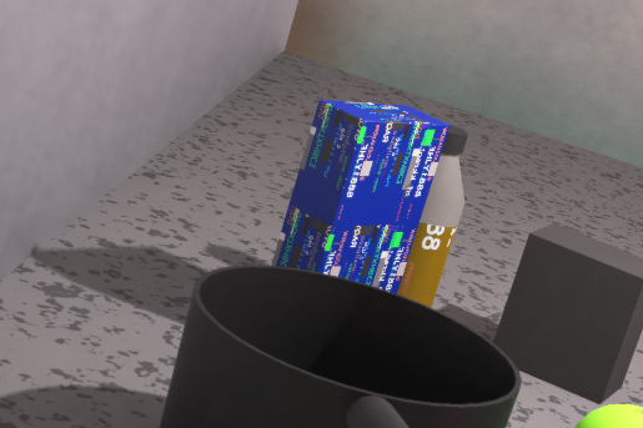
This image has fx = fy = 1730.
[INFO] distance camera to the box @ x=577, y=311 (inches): 46.4
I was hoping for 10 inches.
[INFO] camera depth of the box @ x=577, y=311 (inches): 46.4
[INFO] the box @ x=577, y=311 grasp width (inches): 3.7
